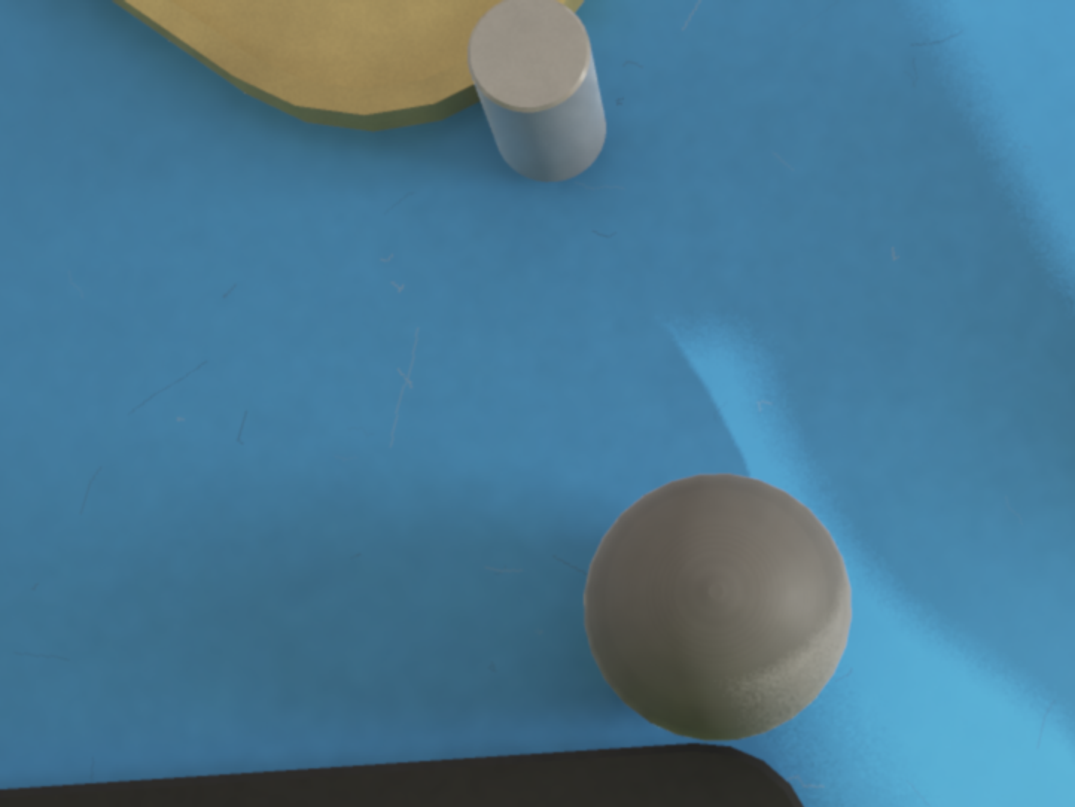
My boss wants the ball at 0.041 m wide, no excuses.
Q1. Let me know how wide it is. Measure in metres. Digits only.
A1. 0.054

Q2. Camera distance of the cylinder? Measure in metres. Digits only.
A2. 0.38

